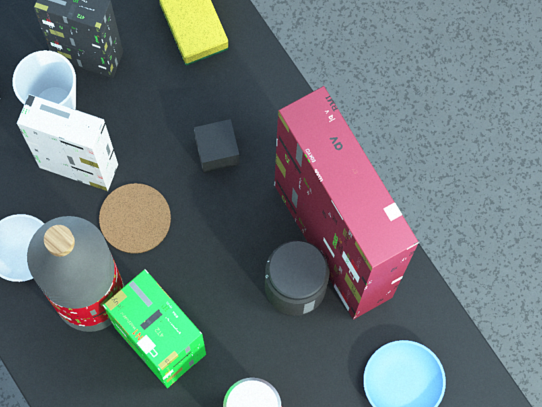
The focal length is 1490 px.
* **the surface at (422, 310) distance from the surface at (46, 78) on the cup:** 0.55 metres
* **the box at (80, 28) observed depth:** 1.75 metres
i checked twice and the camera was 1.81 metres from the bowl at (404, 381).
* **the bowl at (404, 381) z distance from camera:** 1.81 metres
